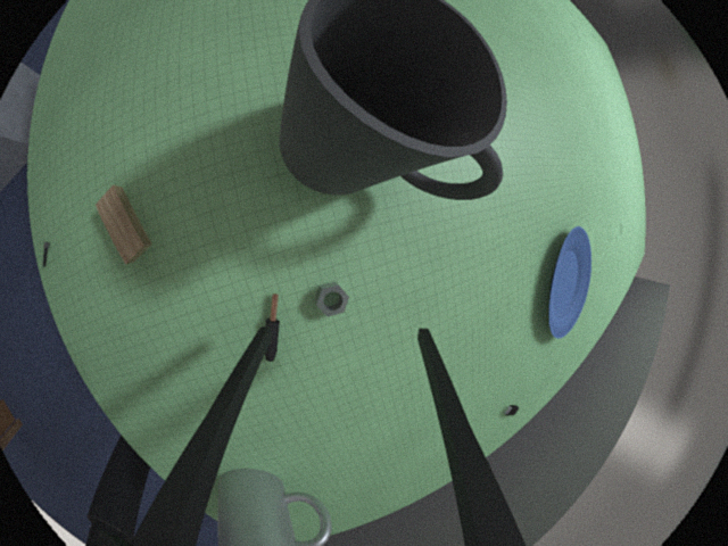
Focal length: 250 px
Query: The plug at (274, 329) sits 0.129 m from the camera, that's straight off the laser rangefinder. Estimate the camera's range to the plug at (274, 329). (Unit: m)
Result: 0.129 m
